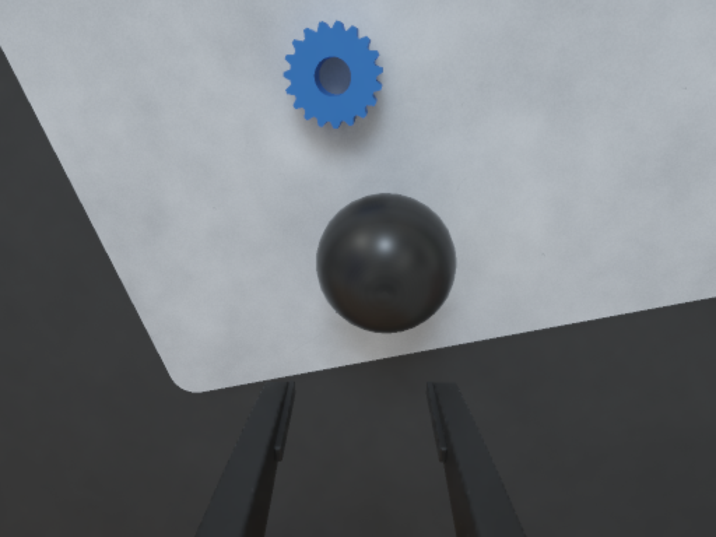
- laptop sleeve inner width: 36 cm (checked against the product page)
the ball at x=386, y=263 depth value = 16 cm
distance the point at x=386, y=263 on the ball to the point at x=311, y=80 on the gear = 8 cm
